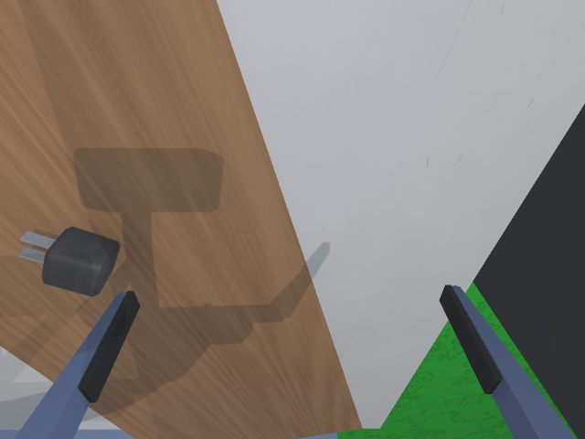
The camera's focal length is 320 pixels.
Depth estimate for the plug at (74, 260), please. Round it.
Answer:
~17 centimeters
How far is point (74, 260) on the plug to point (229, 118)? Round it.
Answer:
~11 centimeters
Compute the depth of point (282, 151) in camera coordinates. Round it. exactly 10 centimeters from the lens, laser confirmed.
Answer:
10 centimeters
